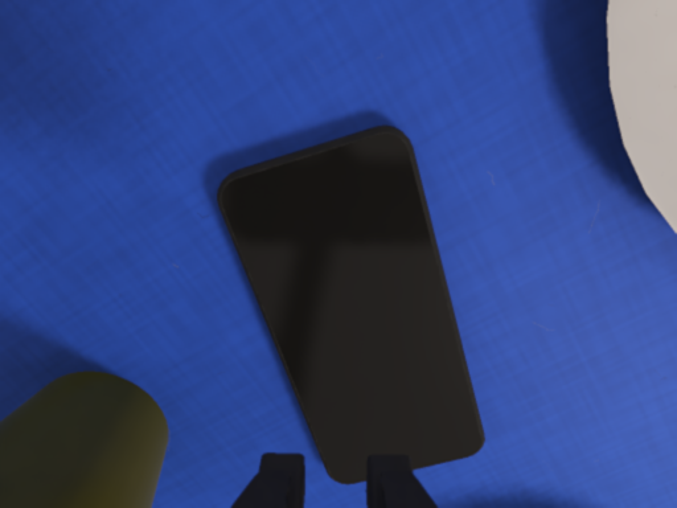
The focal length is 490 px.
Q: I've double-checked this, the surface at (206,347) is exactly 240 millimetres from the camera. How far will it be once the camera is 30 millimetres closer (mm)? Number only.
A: 210
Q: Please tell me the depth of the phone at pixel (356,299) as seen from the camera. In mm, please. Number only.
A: 220
